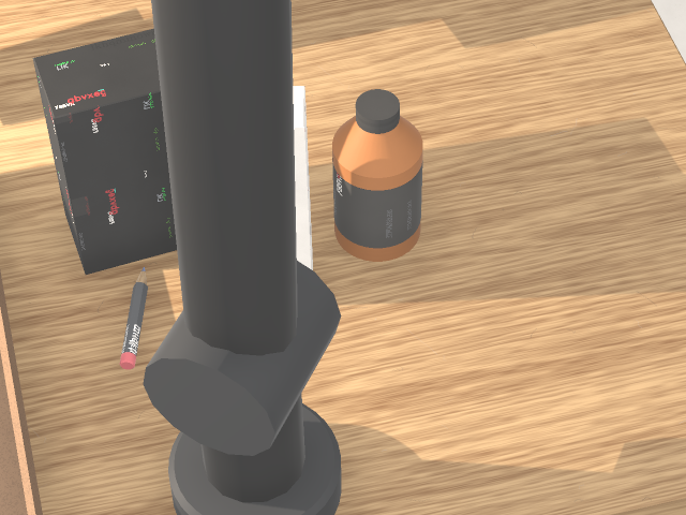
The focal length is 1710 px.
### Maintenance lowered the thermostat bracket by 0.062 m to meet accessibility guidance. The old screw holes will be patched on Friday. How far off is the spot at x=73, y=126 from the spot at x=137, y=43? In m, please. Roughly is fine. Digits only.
0.08

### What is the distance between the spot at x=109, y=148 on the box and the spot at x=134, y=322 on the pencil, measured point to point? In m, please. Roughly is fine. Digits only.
0.13

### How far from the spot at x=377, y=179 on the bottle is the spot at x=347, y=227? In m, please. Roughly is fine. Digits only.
0.06

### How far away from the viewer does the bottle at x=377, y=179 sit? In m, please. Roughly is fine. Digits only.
1.17

